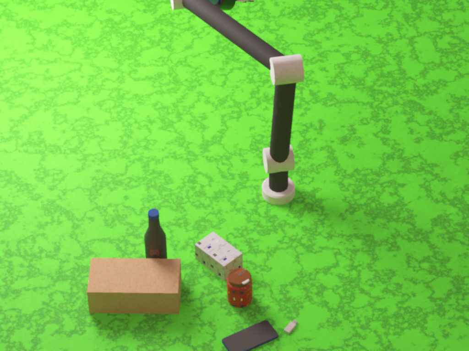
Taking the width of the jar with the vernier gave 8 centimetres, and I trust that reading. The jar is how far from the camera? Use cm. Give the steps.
True span ≈ 8.0 cm (from the question)
Edge pixels: (227, 287), (252, 287)
Span in pixels = 252 - 227 = 25 px
Focal length ≈ 1640 px
Depth = focal length × true span / span in pixels = 1640 × 8.0 / 25 = 524.8 cm
